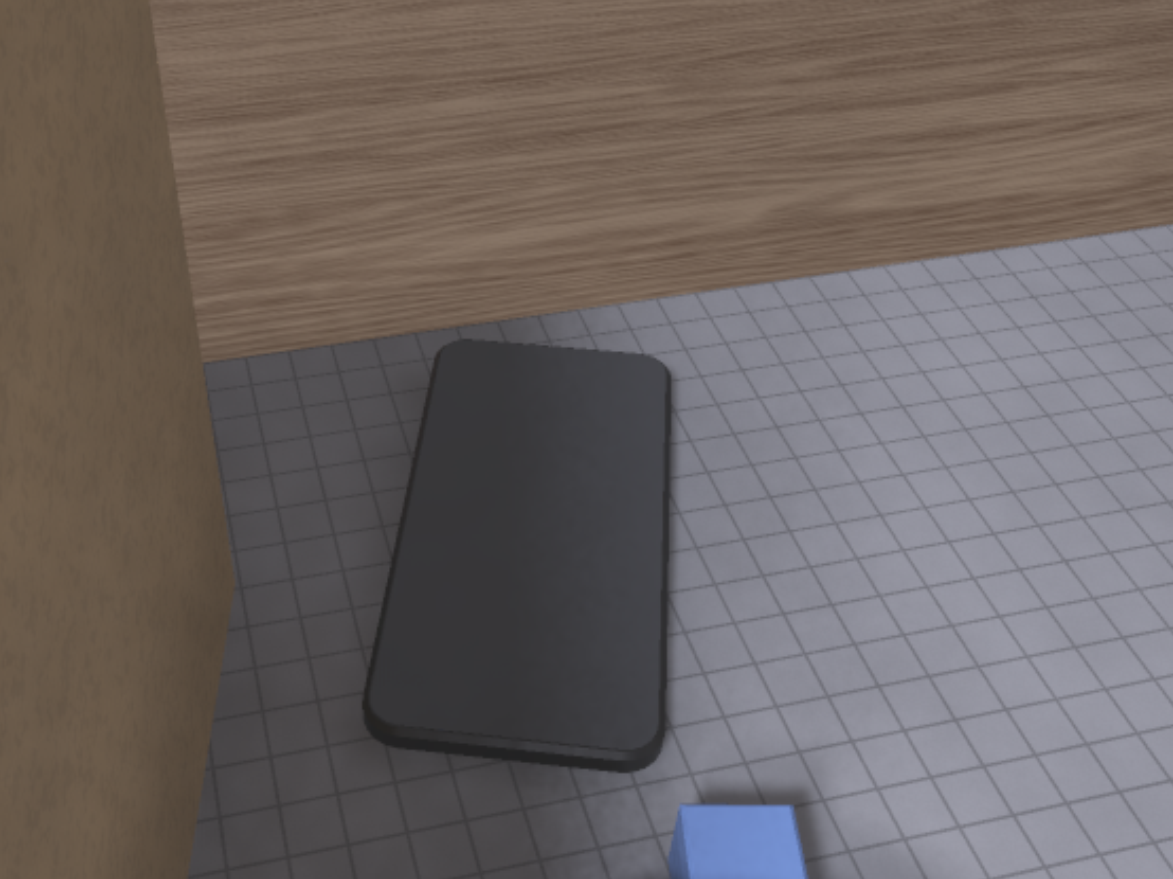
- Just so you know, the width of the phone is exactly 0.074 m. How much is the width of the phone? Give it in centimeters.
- 7.4 cm
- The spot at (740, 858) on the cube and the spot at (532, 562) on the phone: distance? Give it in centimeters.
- 10.7 cm
